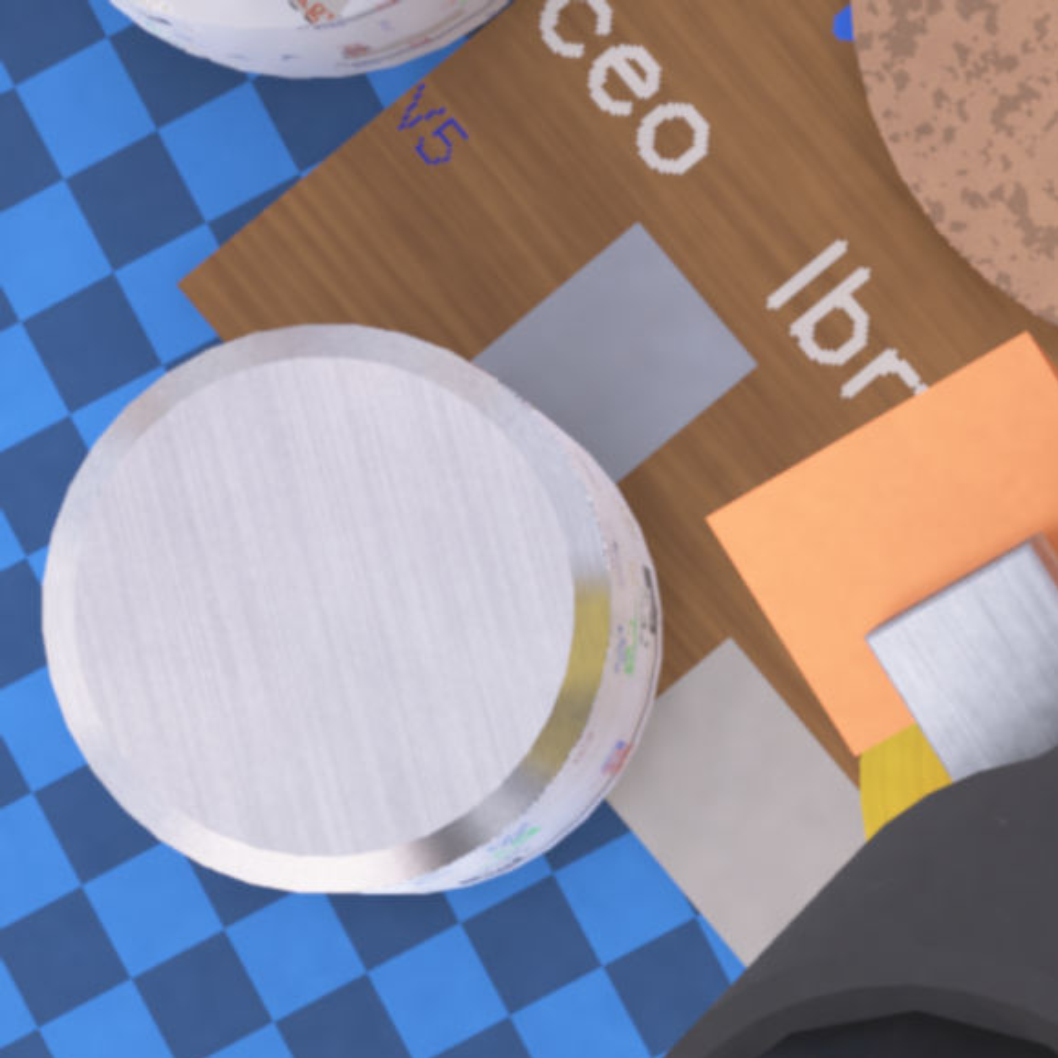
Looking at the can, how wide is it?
Around 0.066 metres.
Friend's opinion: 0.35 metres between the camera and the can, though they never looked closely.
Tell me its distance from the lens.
Around 1.122 metres.
